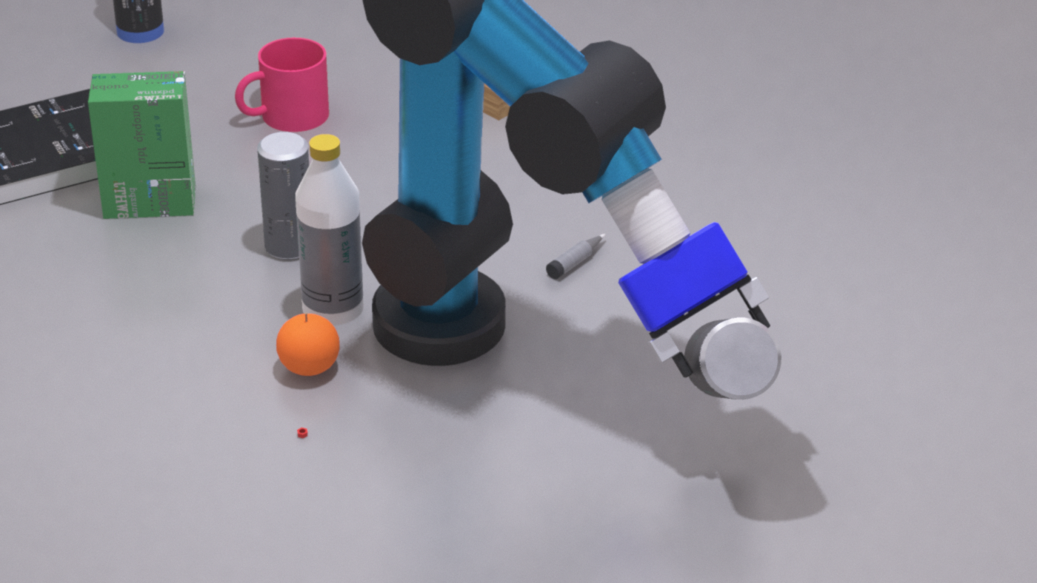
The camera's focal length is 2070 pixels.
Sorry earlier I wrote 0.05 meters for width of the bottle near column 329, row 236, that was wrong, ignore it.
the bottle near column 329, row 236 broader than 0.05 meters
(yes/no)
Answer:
yes
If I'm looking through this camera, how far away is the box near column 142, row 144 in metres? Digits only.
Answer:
2.23
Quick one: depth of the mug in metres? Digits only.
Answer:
2.39
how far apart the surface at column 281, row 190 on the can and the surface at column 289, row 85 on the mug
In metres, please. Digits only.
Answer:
0.26
